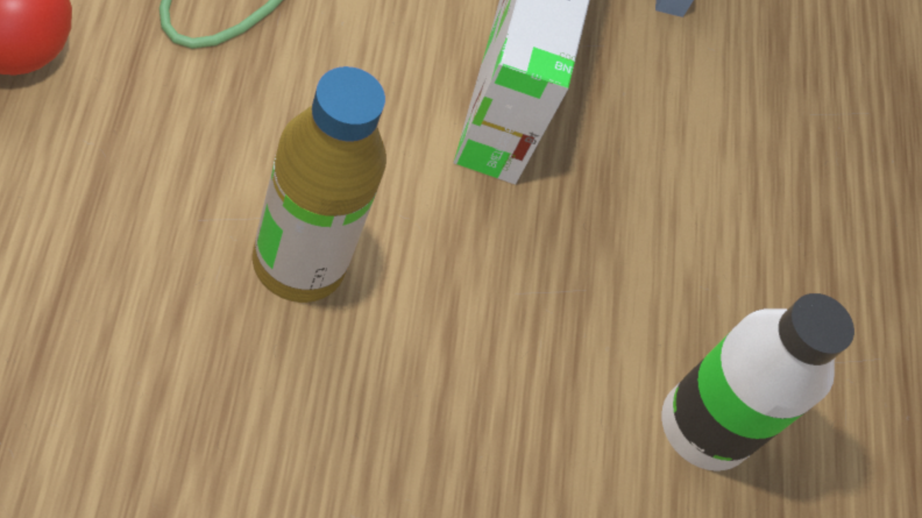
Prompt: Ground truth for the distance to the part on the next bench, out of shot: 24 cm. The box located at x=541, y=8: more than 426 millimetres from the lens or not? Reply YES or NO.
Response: YES

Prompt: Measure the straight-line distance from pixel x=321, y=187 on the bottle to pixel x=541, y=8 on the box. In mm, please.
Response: 176 millimetres or so.

